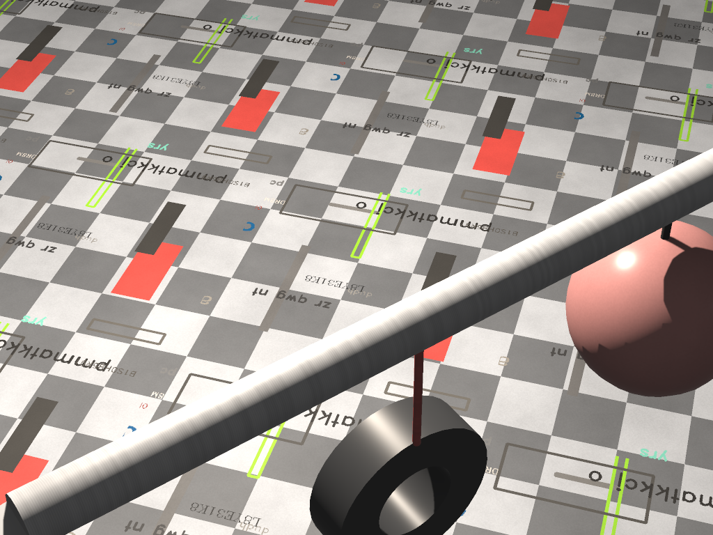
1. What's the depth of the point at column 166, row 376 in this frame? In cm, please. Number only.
69.8
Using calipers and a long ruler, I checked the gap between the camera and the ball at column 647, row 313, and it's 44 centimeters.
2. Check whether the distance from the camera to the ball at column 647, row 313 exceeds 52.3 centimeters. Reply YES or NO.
NO.
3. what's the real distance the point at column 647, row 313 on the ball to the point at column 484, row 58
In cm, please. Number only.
51.7
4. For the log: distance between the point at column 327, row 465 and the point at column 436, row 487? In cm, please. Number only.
5
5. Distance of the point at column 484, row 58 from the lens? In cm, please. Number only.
92.8
